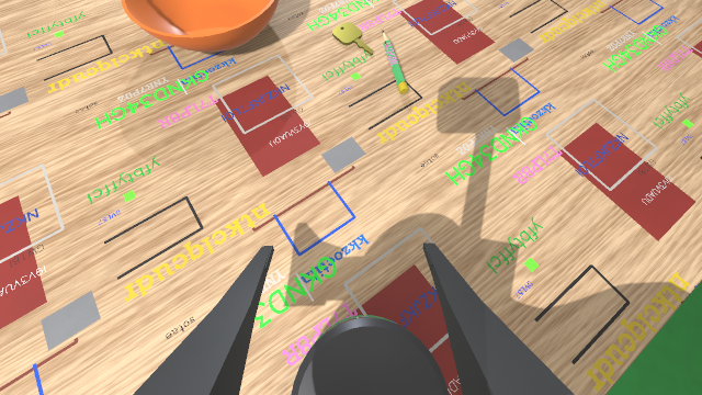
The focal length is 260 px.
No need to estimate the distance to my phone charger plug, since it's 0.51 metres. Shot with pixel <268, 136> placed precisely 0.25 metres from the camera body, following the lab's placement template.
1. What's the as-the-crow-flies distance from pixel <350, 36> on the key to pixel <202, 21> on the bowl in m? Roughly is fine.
~0.18 metres
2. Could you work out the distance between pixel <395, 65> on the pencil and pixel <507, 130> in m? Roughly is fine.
~0.13 metres
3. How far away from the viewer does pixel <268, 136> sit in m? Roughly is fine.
0.25 metres
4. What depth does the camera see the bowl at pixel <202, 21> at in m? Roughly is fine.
~0.3 metres
